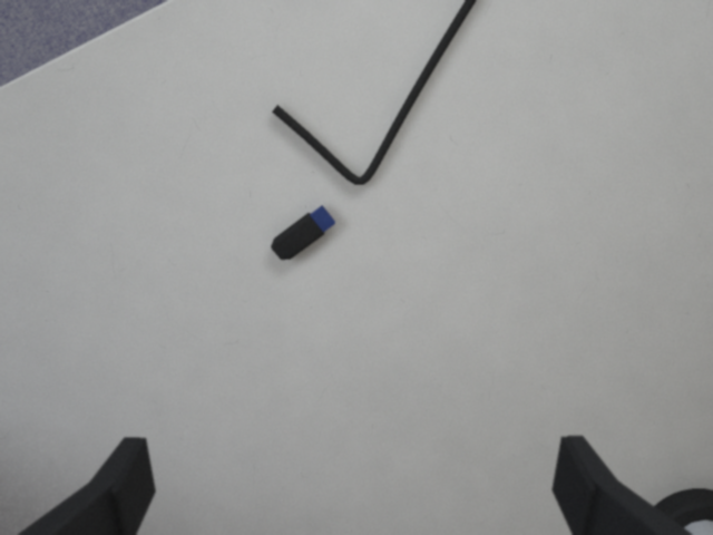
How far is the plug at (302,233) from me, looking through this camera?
399mm or so.
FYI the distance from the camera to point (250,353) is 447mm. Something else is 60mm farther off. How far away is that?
That would be 507mm.
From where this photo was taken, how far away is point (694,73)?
372mm from the camera.
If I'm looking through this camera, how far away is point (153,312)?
The camera is 431mm from point (153,312).
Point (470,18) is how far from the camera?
That's 356mm.
